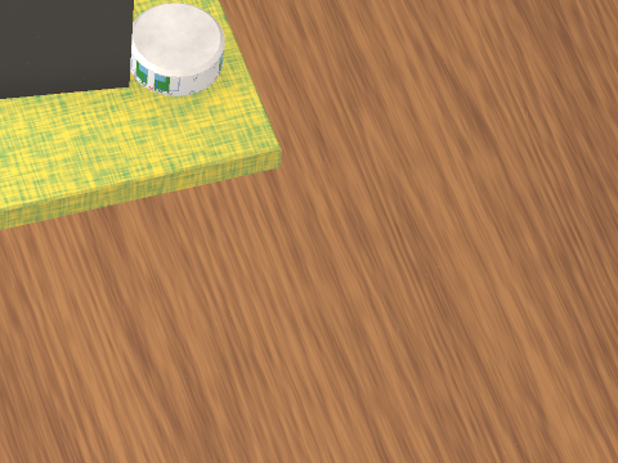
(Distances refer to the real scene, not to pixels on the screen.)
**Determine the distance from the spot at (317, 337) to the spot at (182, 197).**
0.8 feet

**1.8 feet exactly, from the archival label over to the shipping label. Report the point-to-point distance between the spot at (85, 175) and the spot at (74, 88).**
0.3 feet

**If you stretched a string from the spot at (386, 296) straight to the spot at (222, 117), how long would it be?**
3.6 feet

